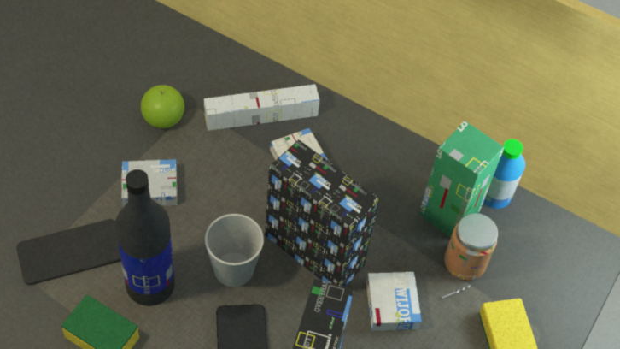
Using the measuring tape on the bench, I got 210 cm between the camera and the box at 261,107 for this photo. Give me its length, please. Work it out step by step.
Distance ≈ 210.0 cm, as given
Opposite edges: (205, 114), (318, 99)
Size in the image = √((318 - 205)² + (114 - 99)²) = 114 px
Focal length ≈ 1050 px
Actual size = distance · size in the image / focal length = 210.0 · 114 / 1050 = 22.8 cm
